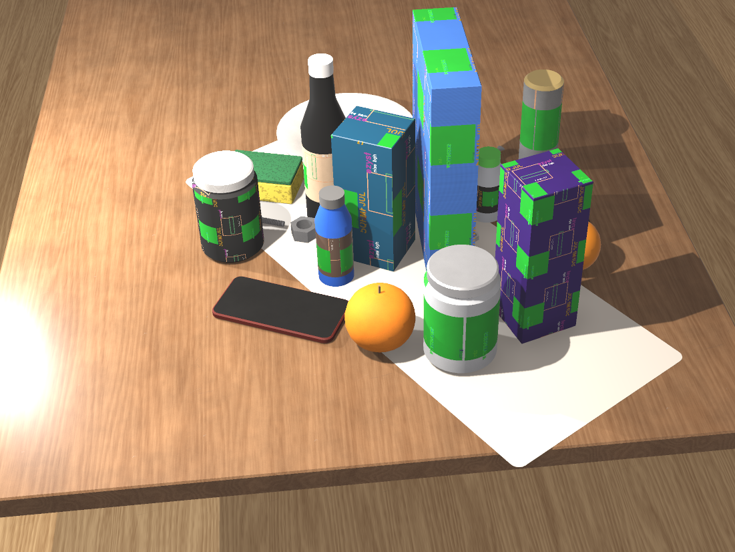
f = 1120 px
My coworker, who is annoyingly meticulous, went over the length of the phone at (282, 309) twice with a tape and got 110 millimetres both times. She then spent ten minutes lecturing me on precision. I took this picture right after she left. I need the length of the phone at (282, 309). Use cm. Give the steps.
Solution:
Actual span ≈ 11.0 cm (from the question)
There's nothing to calculate: the length is 11.0 cm.
